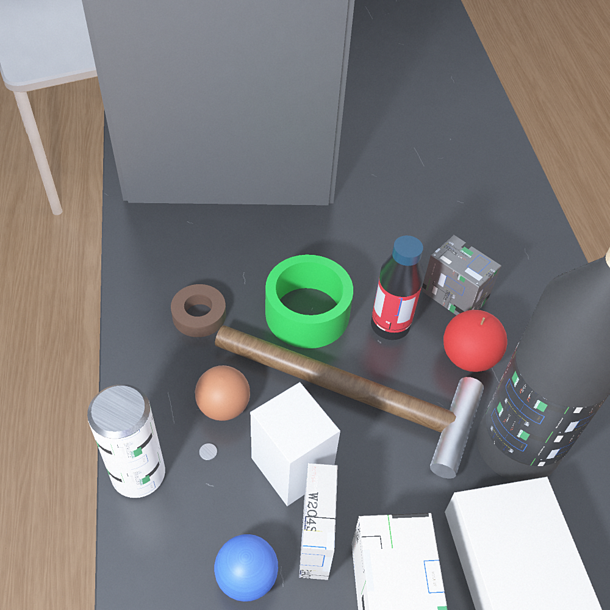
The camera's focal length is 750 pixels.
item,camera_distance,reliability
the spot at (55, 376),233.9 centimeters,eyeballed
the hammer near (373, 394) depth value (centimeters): 79.3
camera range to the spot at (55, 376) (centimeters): 187
